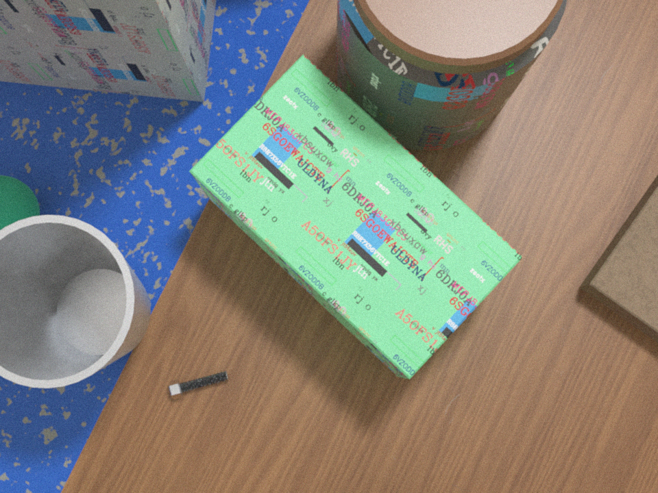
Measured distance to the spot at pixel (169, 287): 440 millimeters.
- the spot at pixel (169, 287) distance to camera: 440 millimeters
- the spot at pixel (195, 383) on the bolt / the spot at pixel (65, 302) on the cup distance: 66 millimeters
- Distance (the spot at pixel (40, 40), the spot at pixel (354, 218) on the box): 134 millimeters
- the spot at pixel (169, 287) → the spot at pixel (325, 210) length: 97 millimeters
